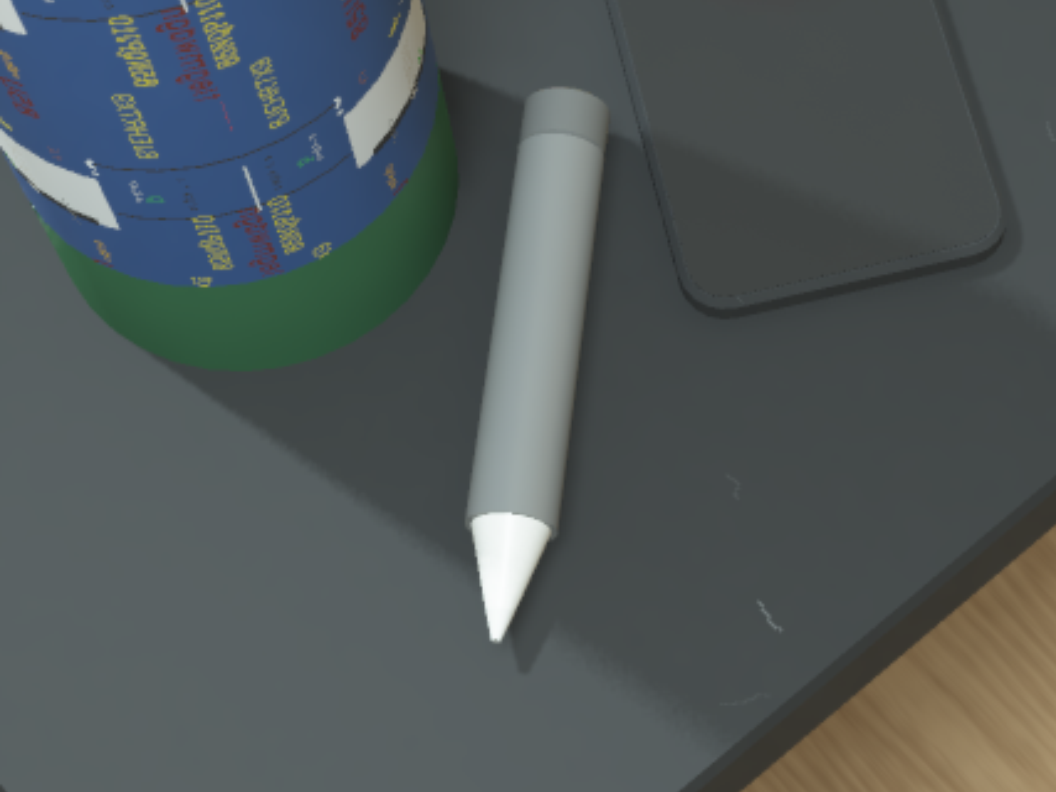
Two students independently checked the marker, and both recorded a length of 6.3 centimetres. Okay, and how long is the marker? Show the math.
Actual span ≈ 6.3 cm (from the question)
There's nothing to calculate: the length is 6.3 cm.
